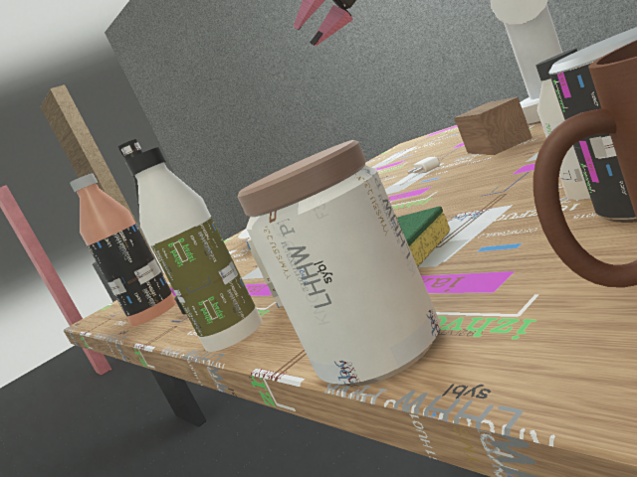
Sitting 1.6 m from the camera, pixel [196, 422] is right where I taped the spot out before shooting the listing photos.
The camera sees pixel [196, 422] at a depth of 1.6 m.
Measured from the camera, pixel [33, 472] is 1.823 m away.
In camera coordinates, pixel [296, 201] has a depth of 0.207 m.
